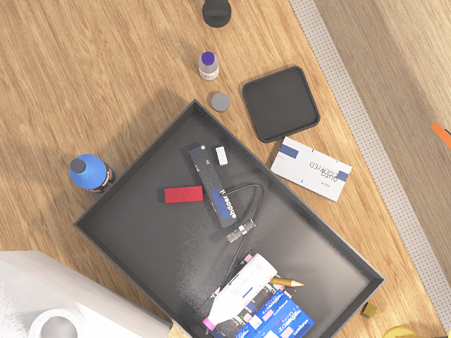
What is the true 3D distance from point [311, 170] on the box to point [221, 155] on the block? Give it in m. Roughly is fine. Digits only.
0.2

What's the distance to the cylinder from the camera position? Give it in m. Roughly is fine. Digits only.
1.9

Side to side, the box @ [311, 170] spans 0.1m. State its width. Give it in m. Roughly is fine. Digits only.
0.1

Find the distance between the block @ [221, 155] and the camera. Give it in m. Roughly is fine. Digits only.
2

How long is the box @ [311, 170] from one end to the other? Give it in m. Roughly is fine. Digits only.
0.2

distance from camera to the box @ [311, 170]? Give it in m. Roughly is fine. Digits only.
2

